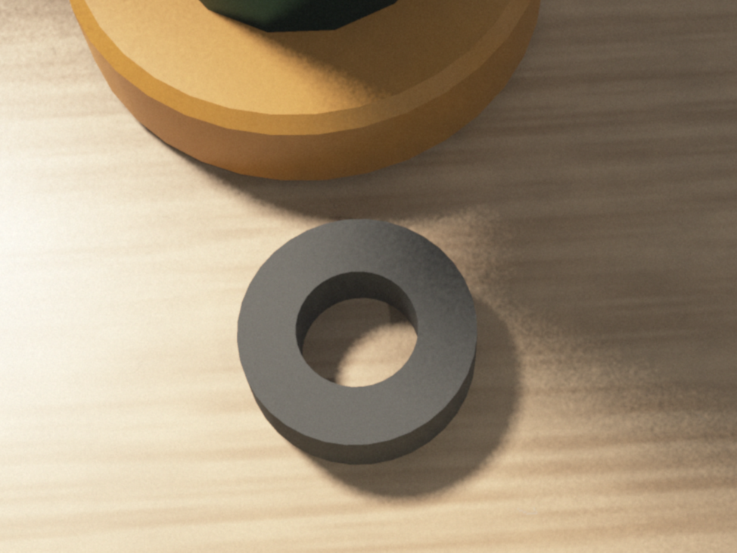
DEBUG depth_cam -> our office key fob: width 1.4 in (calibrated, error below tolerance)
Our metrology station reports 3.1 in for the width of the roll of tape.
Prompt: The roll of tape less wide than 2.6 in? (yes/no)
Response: No

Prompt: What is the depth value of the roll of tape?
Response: 18.5 in

